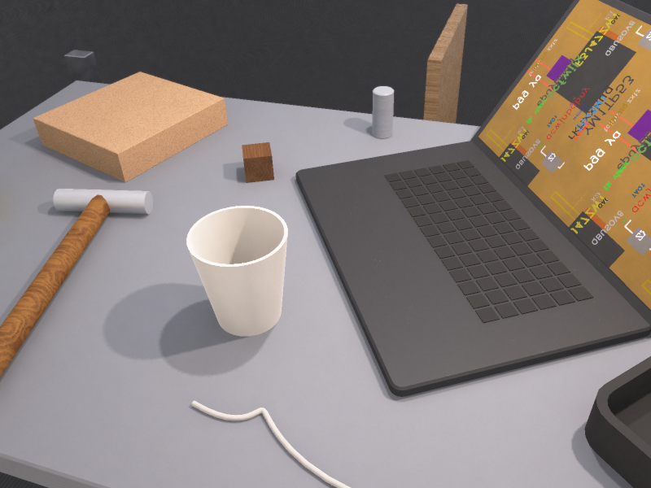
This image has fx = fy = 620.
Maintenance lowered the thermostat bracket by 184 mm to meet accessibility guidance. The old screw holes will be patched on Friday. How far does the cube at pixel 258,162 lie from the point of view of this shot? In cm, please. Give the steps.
Physical span ≈ 3.4 cm
Opposite edges: (244, 164), (272, 160)
Apparent span = √((272 - 244)² + (164 - 160)²) = 28 px
Depth = focal length × physical span / apparent span = 620 × 3.4 / 28 = 75.3 cm
